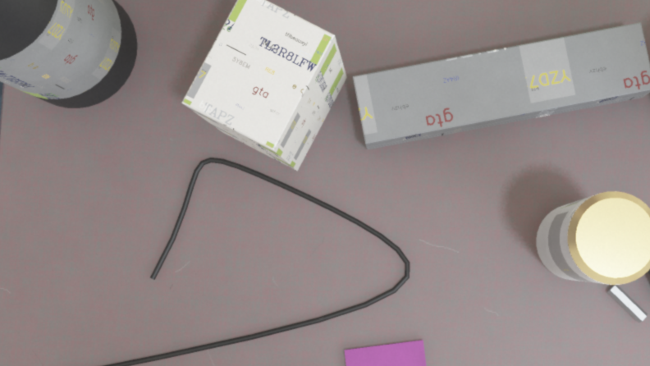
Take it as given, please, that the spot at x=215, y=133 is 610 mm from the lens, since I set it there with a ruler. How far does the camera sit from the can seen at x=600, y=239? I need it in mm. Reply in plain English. The depth is 468 mm.
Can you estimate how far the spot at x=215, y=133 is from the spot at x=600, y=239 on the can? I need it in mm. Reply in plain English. Straight line: 258 mm.
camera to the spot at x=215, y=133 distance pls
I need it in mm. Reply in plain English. I'll go with the given 610 mm.
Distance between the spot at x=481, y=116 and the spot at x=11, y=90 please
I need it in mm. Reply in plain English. It comes to 299 mm.
